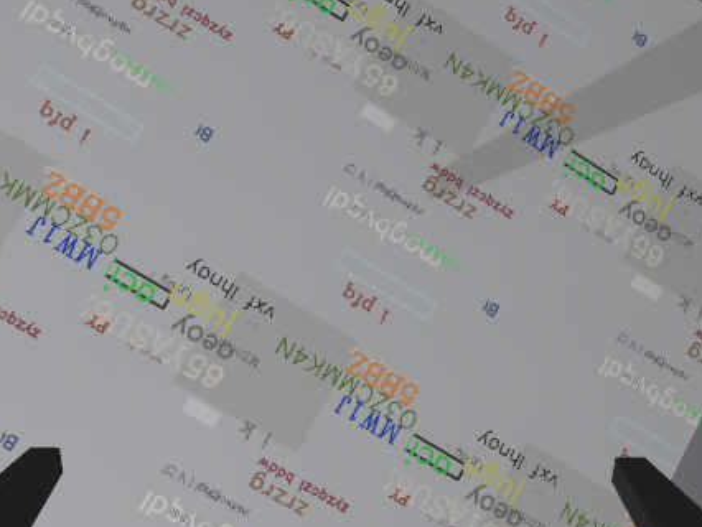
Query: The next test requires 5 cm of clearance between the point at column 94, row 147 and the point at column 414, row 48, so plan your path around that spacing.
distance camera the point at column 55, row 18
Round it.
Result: Roughly 17 cm.
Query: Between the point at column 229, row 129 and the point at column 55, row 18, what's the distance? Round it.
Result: Roughly 5 cm.
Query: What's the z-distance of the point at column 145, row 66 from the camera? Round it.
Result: Roughly 17 cm.
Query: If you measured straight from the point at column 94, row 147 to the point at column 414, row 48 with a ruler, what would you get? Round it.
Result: Roughly 8 cm.
